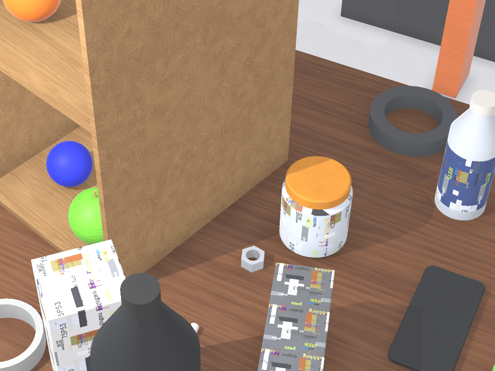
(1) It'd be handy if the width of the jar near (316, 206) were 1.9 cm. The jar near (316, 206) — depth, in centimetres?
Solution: about 112.1 cm
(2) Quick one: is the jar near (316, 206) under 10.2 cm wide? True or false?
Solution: true
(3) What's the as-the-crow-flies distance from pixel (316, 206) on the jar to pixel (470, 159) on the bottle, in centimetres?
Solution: about 19 cm
